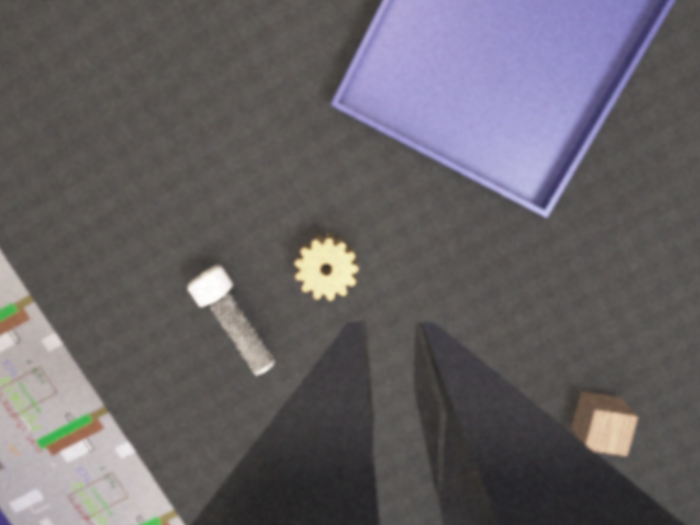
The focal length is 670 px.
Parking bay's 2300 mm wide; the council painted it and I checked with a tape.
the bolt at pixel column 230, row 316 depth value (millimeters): 427
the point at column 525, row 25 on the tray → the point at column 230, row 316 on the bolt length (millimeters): 253
